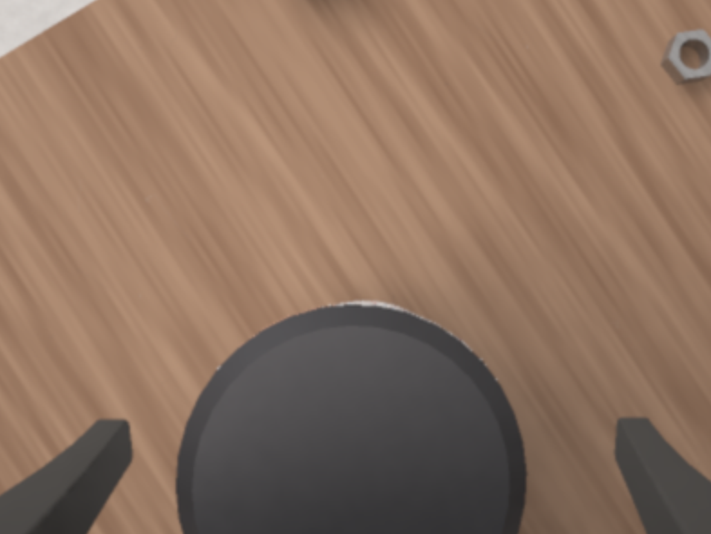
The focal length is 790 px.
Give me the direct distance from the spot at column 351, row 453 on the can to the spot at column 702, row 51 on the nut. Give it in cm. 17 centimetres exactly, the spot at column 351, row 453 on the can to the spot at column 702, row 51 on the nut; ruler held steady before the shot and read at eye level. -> 17 centimetres.
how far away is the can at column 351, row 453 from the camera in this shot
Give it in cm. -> 12.3 centimetres.
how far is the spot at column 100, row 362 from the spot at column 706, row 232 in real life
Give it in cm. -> 17.8 centimetres.
